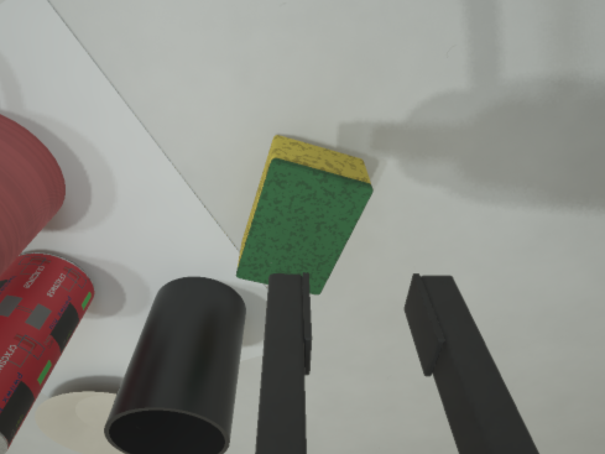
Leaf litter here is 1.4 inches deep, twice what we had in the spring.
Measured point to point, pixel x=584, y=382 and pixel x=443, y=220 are 11.3 inches apart.
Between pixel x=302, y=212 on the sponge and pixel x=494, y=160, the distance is 5.1 inches.
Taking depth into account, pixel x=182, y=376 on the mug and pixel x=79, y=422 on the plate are 11.7 inches apart.
